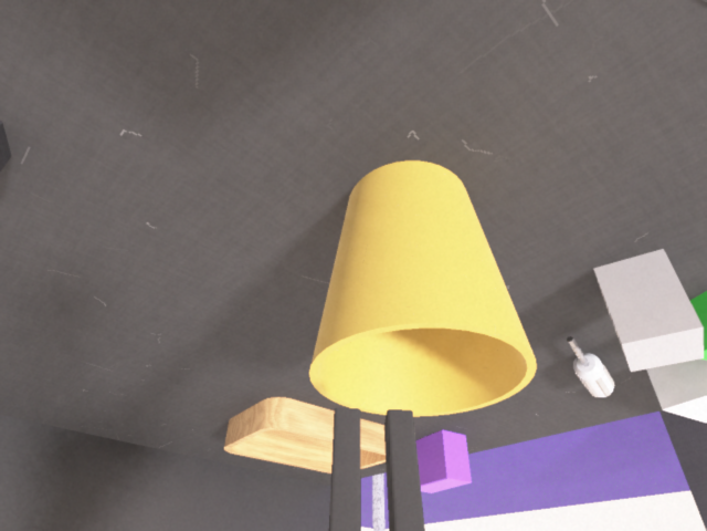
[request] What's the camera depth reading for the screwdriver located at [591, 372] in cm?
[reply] ~32.6 centimetres
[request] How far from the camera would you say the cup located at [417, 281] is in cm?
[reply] ~14.8 centimetres
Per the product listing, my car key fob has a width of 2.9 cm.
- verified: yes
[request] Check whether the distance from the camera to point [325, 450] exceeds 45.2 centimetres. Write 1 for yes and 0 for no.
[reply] 1
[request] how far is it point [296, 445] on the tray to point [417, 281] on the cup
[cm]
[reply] ~42.5 centimetres
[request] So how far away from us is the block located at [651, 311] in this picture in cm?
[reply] ~22.9 centimetres
